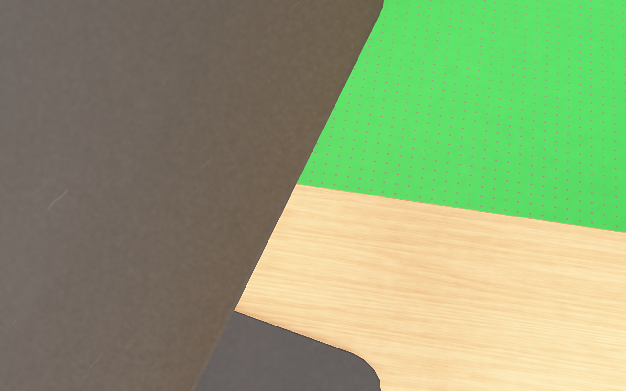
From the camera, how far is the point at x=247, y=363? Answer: roughly 643 mm
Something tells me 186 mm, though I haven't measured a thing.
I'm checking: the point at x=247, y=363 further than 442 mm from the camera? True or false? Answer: true
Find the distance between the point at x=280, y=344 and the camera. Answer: roughly 652 mm
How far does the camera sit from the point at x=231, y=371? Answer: roughly 640 mm
